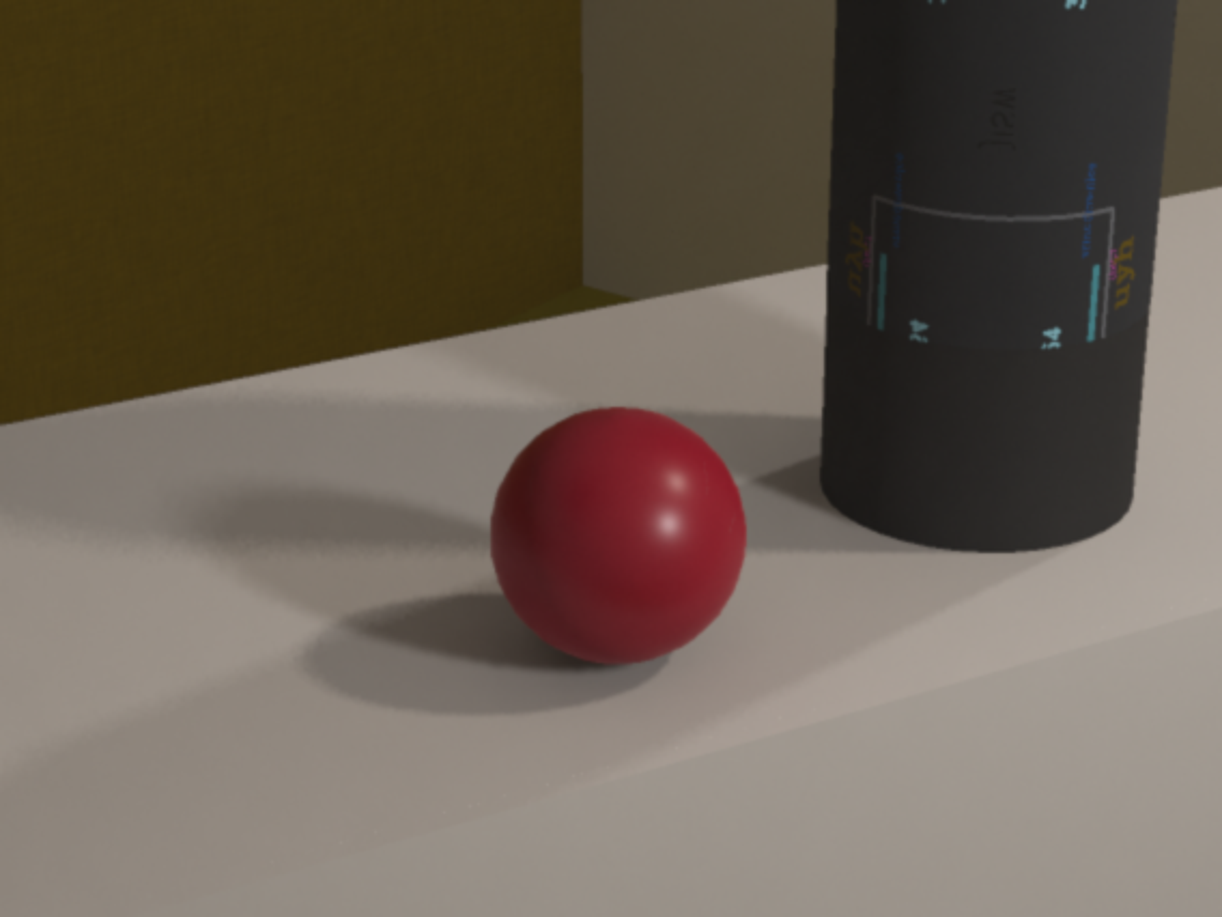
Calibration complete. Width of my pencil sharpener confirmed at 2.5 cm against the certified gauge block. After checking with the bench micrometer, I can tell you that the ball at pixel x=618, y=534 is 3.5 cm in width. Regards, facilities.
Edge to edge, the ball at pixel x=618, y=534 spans 3.5 cm.
